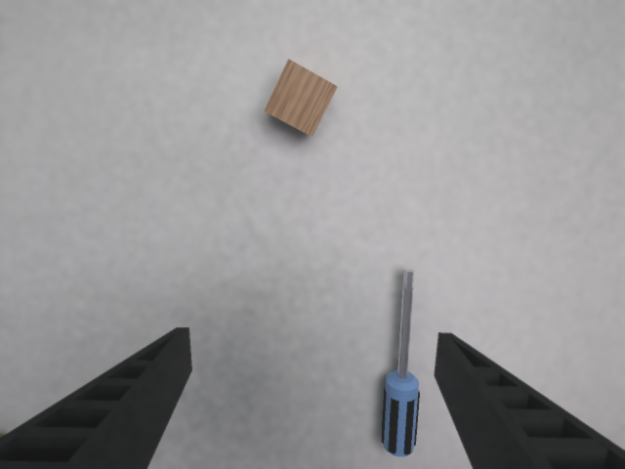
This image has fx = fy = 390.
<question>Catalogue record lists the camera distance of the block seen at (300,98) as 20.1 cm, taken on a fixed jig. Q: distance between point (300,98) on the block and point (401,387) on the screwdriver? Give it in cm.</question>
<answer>~19.1 cm.</answer>
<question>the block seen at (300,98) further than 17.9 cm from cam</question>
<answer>Yes.</answer>
